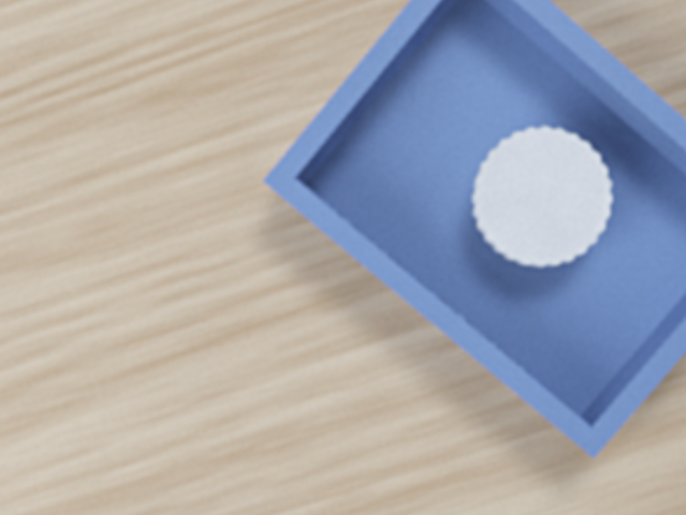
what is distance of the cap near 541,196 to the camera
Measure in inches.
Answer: I'd say 10.8 in.
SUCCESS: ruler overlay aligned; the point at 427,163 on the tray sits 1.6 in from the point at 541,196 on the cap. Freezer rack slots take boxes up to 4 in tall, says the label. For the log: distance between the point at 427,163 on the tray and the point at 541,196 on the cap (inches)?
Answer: 1.6 in, as you mentioned.
